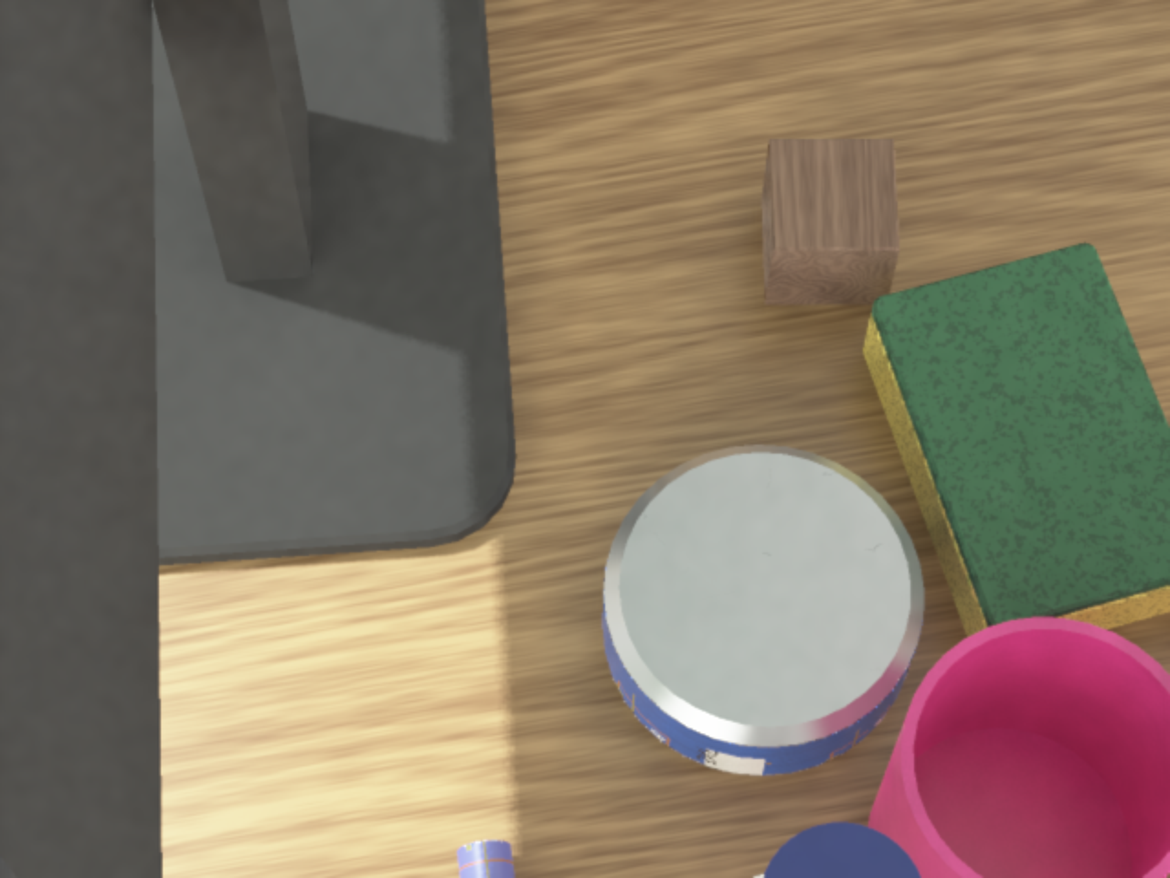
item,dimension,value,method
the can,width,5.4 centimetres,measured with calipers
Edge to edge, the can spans 5.4 centimetres.
